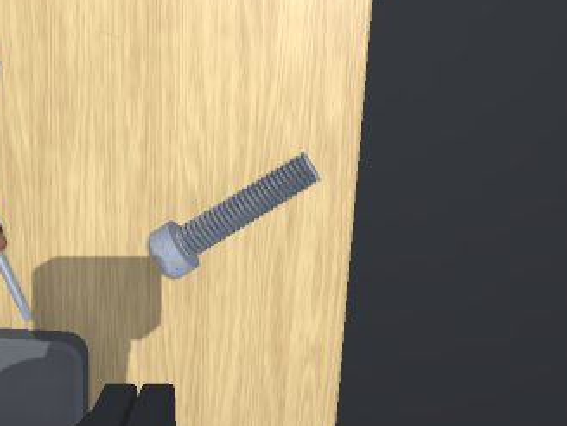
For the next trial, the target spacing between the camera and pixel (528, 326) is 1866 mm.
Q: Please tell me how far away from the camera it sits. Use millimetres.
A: 1297 mm
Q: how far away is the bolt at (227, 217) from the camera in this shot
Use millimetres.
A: 345 mm
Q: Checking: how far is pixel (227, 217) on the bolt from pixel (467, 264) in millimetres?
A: 1001 mm
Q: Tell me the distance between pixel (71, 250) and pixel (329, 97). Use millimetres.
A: 178 mm
